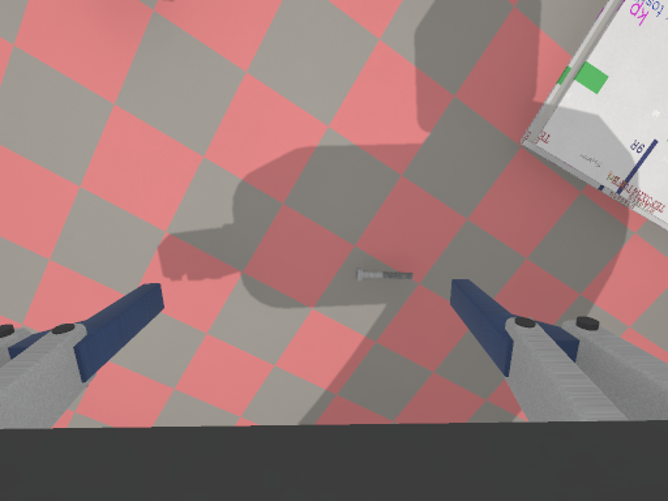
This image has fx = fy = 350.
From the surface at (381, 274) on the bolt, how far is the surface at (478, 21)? 0.097 meters.
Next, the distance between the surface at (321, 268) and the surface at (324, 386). 0.06 meters.
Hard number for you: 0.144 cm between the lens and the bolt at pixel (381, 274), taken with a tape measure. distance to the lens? I think there's been a mix-up: it looks like 0.144 meters, not 0.144 cm.
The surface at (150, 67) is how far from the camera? 0.119 meters.
